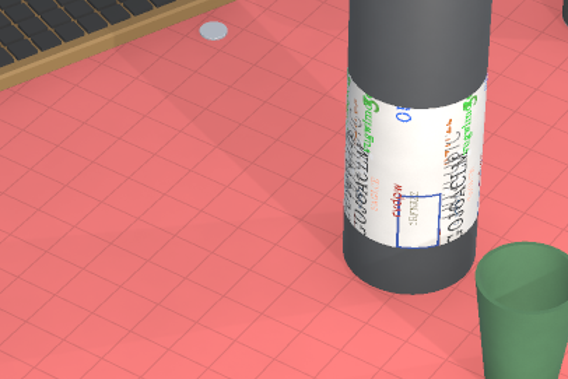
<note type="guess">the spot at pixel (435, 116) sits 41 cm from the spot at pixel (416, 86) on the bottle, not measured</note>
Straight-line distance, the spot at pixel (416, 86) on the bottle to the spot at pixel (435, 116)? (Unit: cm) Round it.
3 cm
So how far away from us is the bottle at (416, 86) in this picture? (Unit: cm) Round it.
173 cm
